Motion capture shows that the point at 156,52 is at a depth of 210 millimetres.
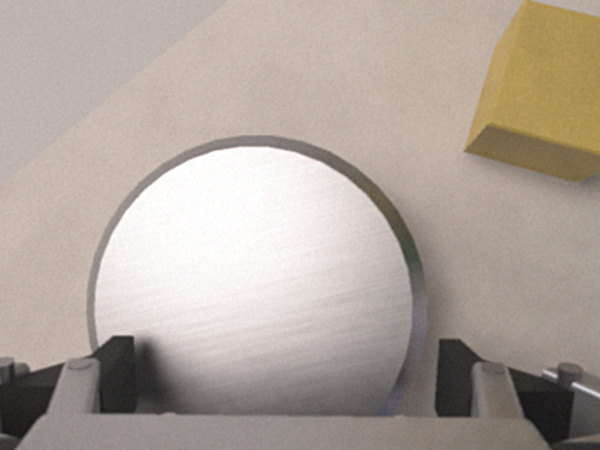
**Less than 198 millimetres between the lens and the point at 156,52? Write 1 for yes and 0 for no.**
0

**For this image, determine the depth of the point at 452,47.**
200 millimetres

